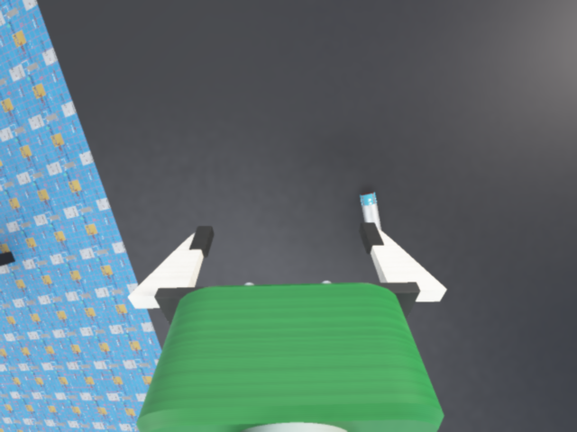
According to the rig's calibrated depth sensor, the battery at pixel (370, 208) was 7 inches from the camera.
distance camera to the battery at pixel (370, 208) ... 7 inches
